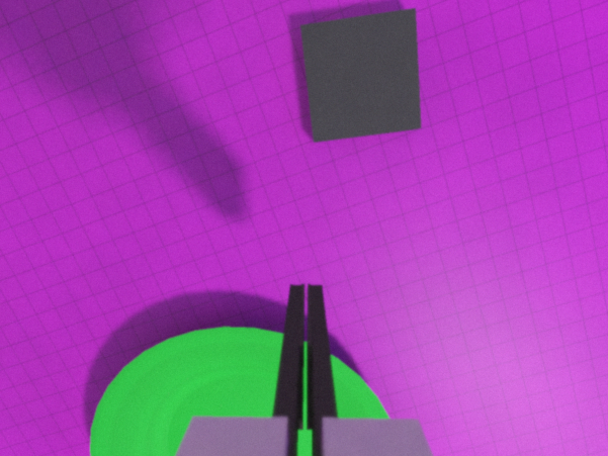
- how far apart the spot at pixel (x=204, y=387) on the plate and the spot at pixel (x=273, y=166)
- 12.3 cm
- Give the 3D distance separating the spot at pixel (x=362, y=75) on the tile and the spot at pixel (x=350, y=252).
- 7.9 cm
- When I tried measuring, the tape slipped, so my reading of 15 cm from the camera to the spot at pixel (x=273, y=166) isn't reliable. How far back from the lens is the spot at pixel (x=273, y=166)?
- 14.8 cm
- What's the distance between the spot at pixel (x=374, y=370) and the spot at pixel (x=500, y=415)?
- 7.3 cm
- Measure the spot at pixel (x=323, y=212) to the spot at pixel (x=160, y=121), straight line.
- 8.7 cm
